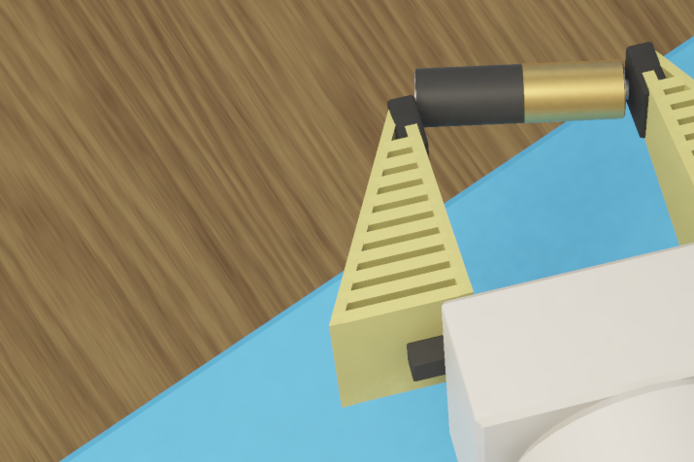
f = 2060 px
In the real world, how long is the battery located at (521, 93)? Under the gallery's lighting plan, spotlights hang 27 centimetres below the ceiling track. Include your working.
Distance from the camera ~ 48.8 cm
Opposite edges: (416, 98), (629, 88)
Span in pixels = sqrt((629 - 416)**2 + (98 - 88)**2) = 213 px
Physical span = distance from the camera * span in pixels / focal length = 48.8 * 213 / 2060 = 5.0 cm
